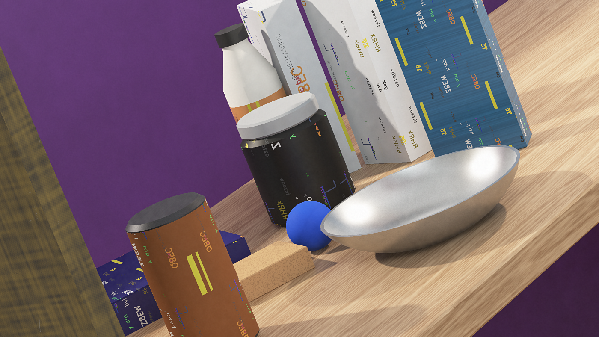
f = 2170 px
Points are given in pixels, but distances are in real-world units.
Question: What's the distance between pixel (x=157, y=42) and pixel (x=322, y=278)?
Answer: 0.78 metres

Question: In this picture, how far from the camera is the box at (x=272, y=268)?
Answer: 1.8 metres

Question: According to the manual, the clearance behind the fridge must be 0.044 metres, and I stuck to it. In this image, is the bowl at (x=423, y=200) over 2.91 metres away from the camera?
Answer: No

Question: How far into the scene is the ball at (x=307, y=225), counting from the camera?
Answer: 1.84 metres

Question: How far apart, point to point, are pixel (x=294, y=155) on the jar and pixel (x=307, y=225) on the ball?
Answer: 0.12 metres

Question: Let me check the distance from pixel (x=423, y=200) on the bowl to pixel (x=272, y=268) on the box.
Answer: 0.15 metres

